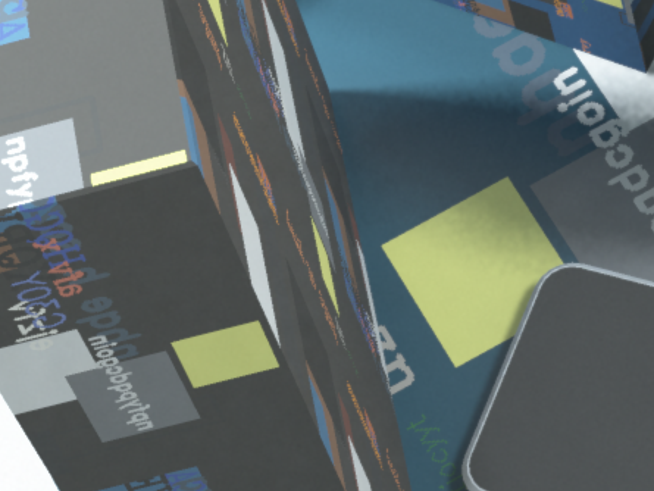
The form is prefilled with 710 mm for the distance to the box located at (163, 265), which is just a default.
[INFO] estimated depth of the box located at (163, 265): 630 mm
